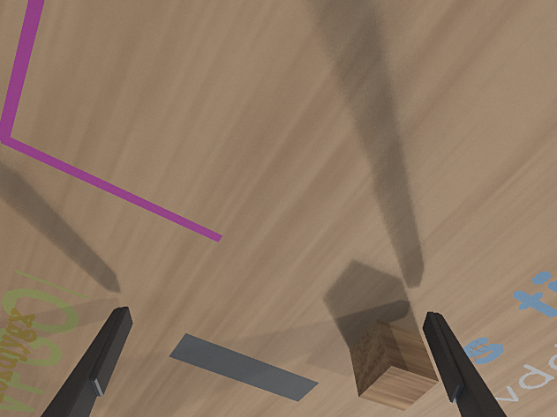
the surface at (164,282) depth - 0.133 m
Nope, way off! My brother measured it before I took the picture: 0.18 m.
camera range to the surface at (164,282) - 0.18 m
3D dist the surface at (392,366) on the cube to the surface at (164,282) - 0.11 m
